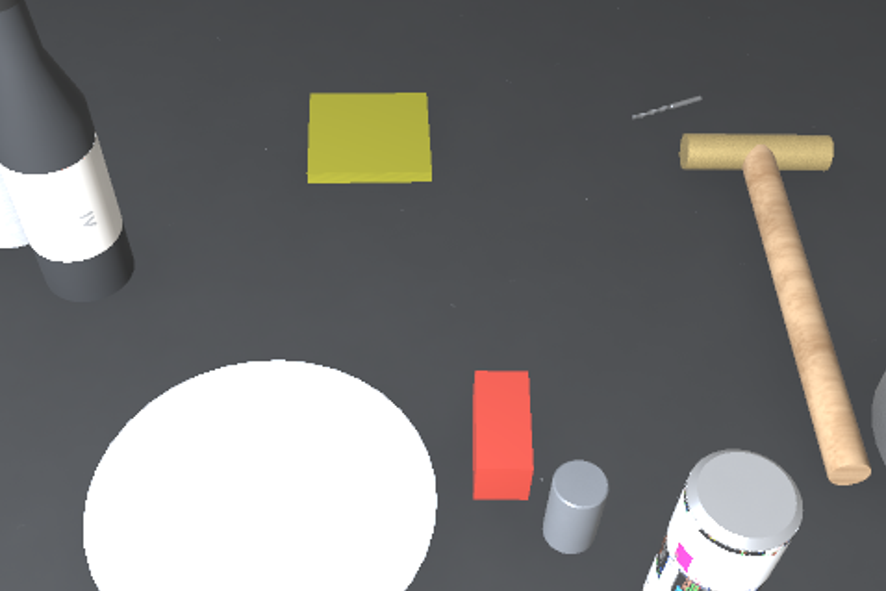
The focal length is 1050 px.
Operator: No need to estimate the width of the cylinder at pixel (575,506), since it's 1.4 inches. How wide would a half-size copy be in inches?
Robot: That would be 0.7 inches.
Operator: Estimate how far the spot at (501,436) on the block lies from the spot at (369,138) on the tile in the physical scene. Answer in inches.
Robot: I get 14.1 inches.
